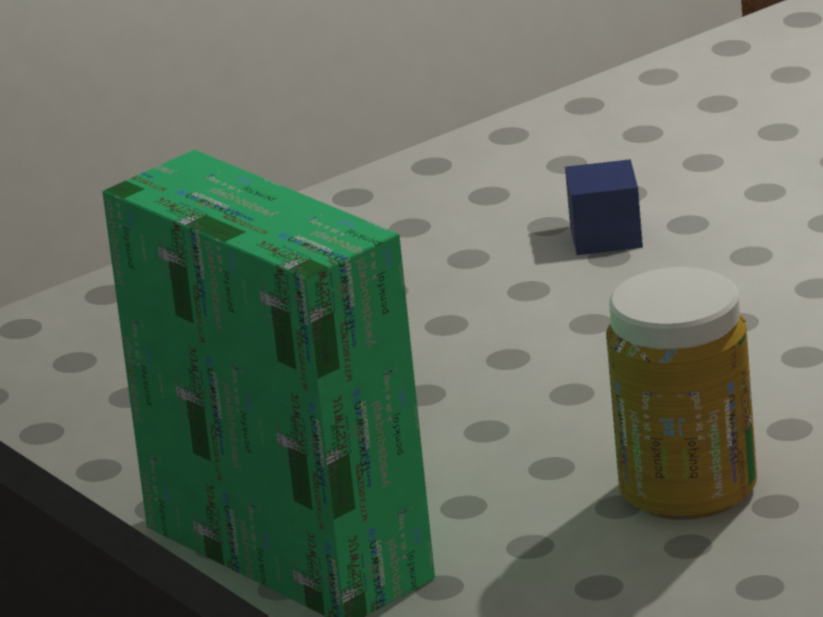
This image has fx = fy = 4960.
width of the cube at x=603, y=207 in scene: 4 cm
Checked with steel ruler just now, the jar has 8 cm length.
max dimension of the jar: 8 cm
